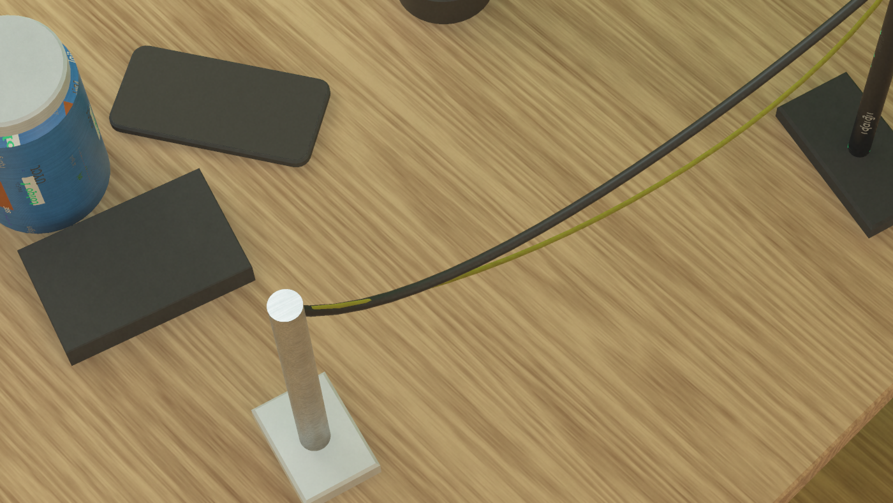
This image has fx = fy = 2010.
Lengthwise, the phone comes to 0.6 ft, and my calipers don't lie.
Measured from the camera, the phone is 5.8 ft away.
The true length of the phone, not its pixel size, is 0.6 ft.
